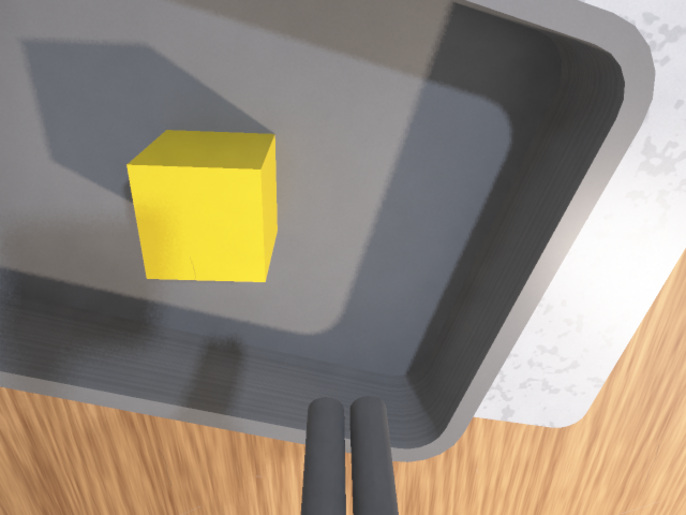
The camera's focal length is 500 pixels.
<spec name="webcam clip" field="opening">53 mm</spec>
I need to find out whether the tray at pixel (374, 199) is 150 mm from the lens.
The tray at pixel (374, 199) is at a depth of 198 mm.
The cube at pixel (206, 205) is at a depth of 155 mm.
